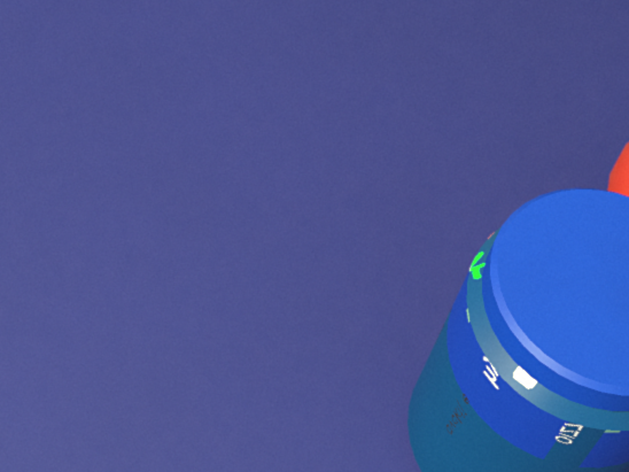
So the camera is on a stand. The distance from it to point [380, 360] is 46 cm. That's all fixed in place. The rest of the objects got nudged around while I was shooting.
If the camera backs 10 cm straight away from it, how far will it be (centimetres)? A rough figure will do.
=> 56 cm.
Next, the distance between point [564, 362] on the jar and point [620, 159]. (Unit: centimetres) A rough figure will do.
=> 13 cm.
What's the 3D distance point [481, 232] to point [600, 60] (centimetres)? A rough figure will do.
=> 10 cm.
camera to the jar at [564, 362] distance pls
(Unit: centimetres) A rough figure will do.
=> 36 cm.
